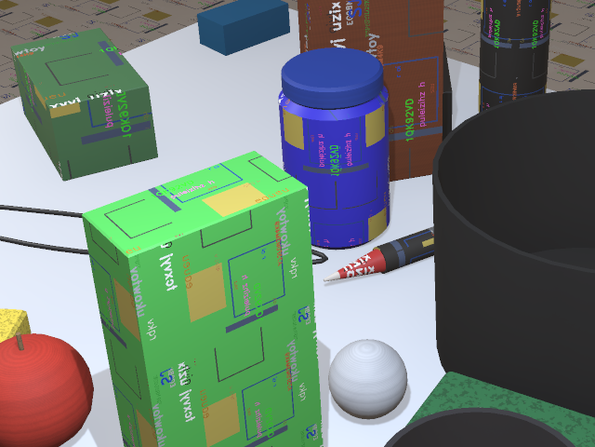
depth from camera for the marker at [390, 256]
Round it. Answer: Around 0.73 metres.
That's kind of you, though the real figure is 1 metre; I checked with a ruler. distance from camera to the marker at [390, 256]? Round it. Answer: 1 metre.
